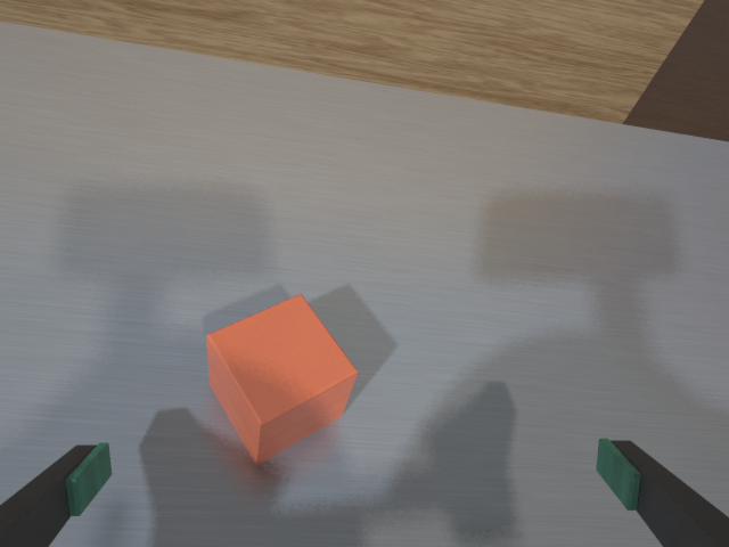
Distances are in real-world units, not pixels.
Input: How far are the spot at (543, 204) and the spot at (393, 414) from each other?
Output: Looks like 12.6 cm.
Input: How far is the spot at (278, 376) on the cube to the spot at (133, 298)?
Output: 6.6 cm or so.
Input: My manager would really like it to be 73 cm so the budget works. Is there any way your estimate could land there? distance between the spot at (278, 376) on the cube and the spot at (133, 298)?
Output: Roughly 6.6 cm.
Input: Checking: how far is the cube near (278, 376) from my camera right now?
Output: About 12.8 cm from the camera.
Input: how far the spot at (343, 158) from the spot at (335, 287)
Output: Just about 6.9 cm.
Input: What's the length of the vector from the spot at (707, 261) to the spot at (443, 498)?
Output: It comes to 16.6 cm.
